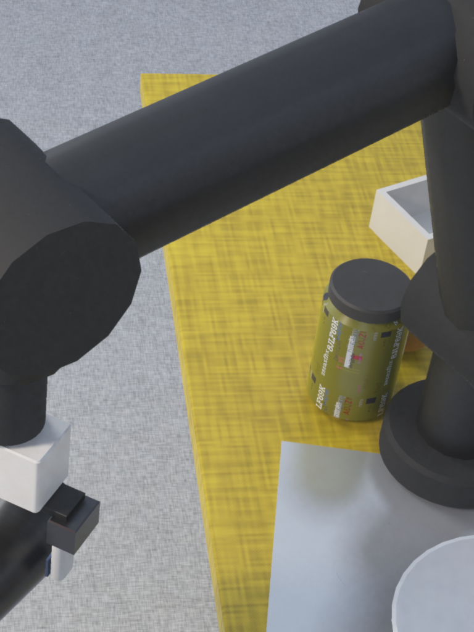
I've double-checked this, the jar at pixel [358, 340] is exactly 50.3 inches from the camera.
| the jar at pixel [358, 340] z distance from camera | 50.3 inches. |
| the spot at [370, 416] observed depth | 52.9 inches. |
